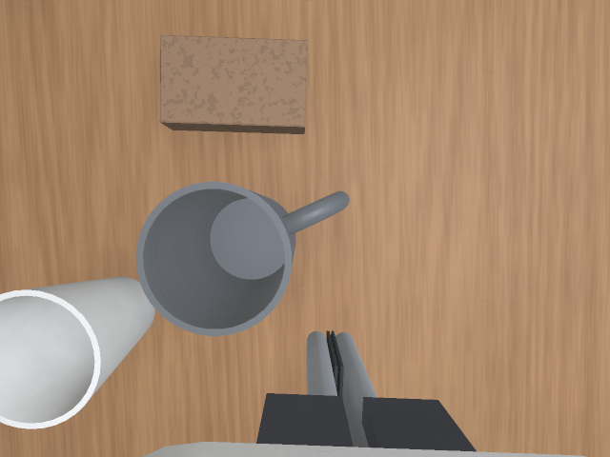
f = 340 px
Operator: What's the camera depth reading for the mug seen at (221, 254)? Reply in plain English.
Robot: The mug seen at (221, 254) sits about 246 mm away.
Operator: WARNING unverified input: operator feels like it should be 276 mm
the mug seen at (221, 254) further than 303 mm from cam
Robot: no
